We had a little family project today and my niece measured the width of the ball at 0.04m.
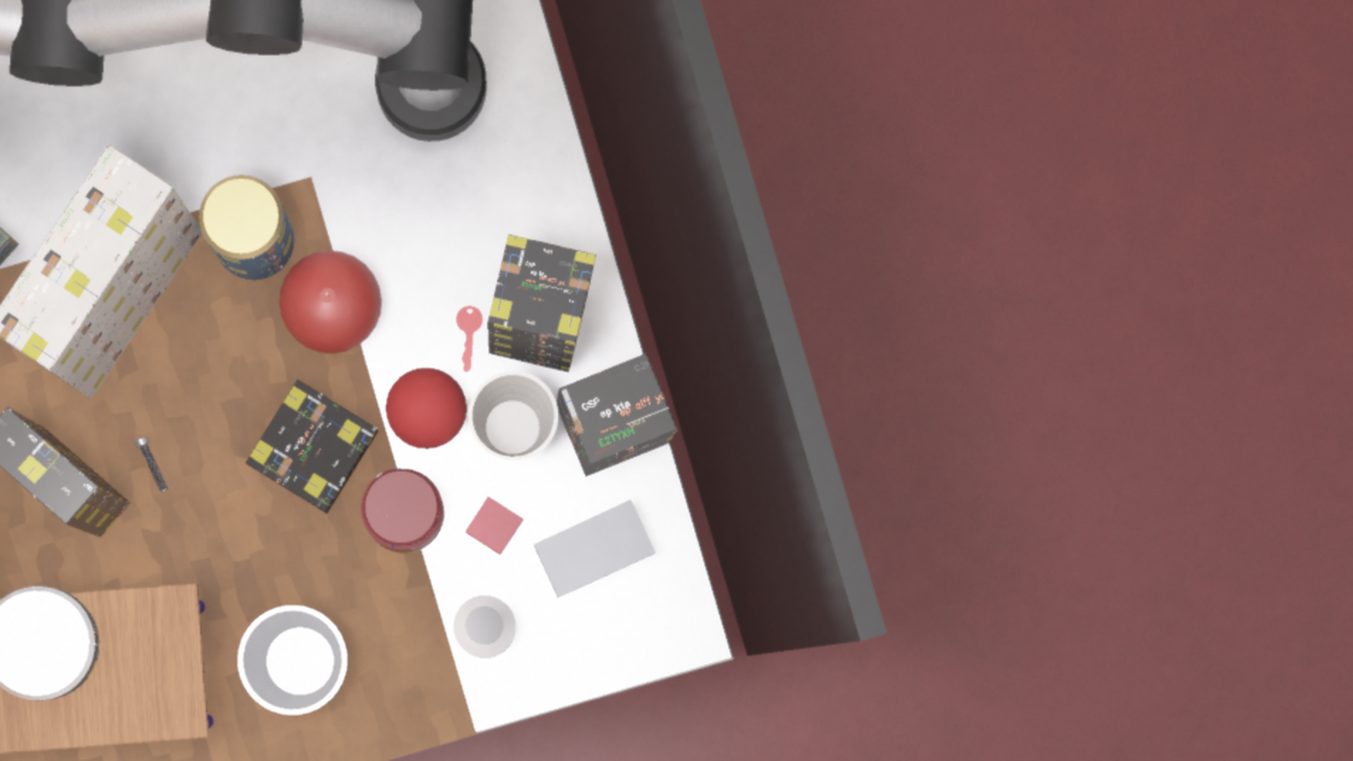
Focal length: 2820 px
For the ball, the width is 0.04m.
